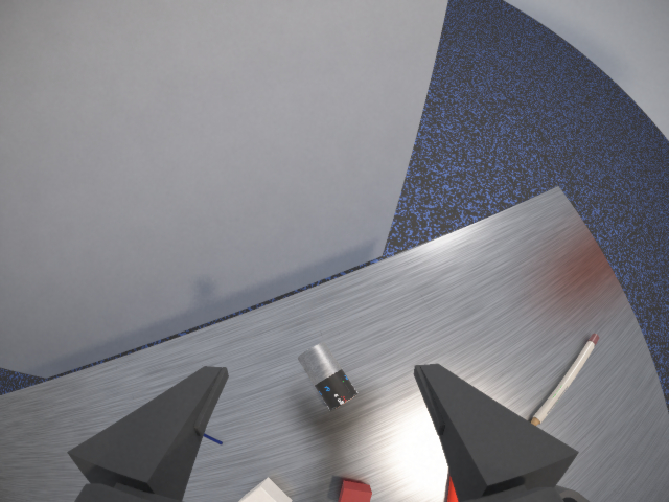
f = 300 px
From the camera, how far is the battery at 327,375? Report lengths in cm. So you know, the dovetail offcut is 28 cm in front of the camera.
21.5
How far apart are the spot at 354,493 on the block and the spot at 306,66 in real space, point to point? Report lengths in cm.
52.2
